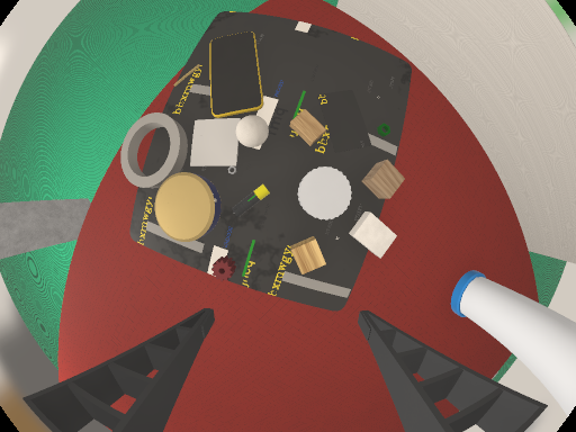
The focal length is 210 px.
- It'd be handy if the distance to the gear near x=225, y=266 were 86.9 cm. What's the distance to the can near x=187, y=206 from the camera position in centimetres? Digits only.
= 23.3
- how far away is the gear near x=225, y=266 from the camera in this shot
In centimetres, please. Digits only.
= 25.2
